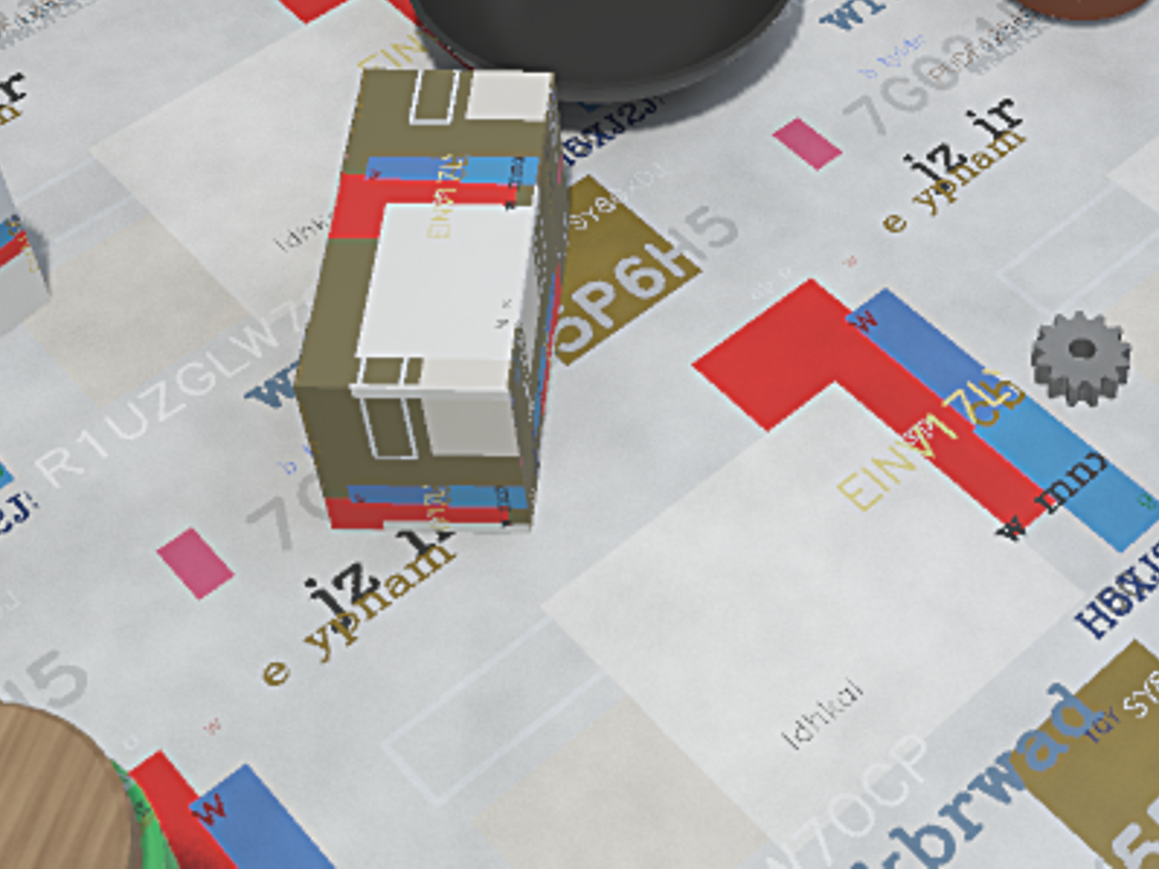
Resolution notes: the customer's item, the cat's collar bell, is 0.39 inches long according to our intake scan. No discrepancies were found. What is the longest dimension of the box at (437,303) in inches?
Approximately 6 inches
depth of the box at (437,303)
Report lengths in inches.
Approximately 26 inches
